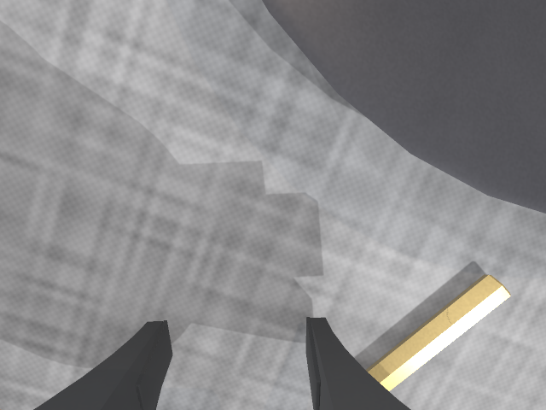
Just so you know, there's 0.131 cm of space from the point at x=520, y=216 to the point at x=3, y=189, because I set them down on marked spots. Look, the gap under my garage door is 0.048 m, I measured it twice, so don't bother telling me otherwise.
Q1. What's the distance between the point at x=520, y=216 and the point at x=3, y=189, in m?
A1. It looks closer to 0.131 m, so I'd double-check that 0.131 cm.

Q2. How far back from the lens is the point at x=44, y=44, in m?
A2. 0.073 m

